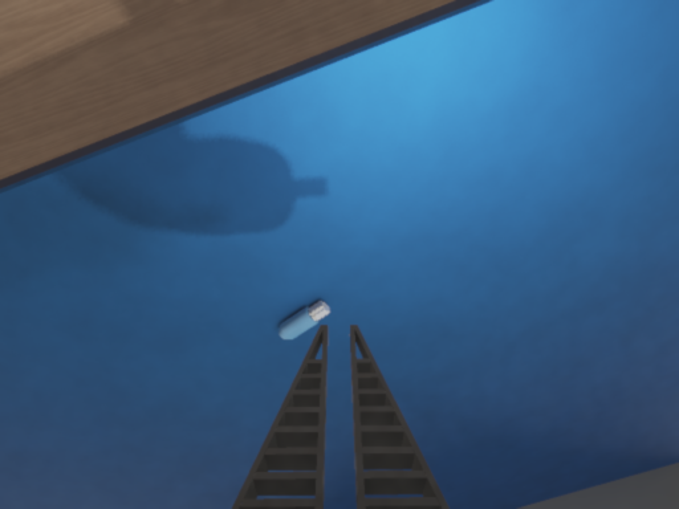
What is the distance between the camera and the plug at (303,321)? Approximately 310 millimeters.
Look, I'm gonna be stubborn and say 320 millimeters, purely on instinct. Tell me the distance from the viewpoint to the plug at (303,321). Approximately 310 millimeters.
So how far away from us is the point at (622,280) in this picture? Approximately 367 millimeters.
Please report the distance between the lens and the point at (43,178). Approximately 215 millimeters.
